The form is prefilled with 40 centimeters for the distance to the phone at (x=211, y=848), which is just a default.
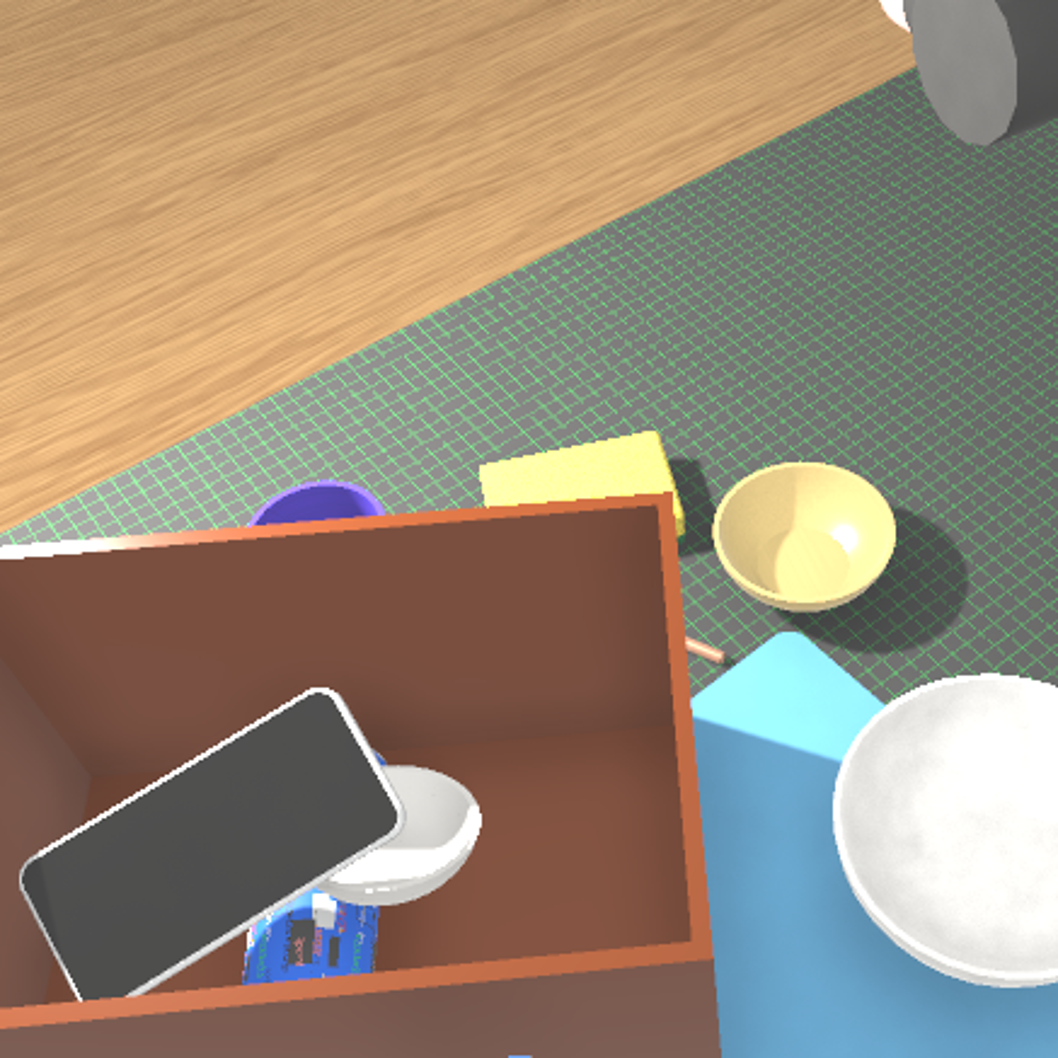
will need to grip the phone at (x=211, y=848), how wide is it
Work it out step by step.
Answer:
Distance ≈ 55.6 cm
Edge pixels: (167, 778), (254, 923)
Span in the image = √((254 − 167)² + (923 − 778)²) = 169 px
Focal length ≈ 1420 px
Real span = distance × span in the image ÷ focal length = 55.6 × 169 ÷ 1420 = 6.6 cm
